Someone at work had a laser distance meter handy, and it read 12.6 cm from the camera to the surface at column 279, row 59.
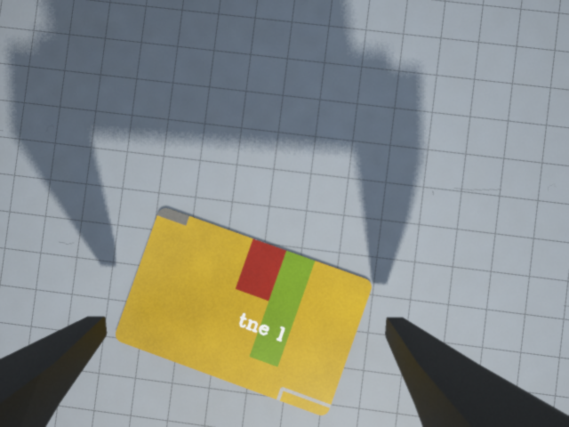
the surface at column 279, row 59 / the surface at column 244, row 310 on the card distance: 8 cm.
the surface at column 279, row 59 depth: 12.6 cm.
